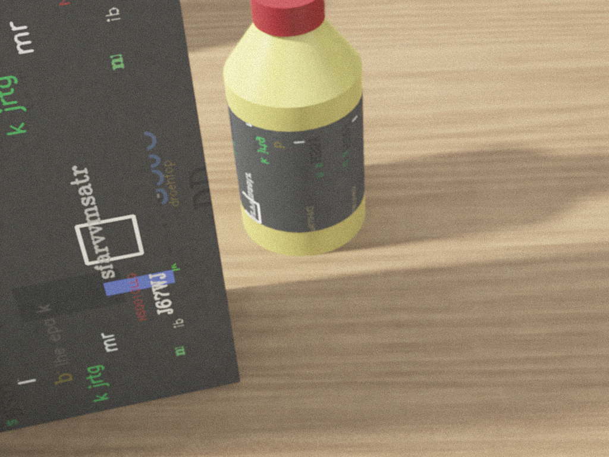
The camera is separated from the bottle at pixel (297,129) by 41 centimetres.
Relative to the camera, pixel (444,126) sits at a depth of 52.6 centimetres.
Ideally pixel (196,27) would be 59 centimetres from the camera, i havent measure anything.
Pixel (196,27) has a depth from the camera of 61.4 centimetres.
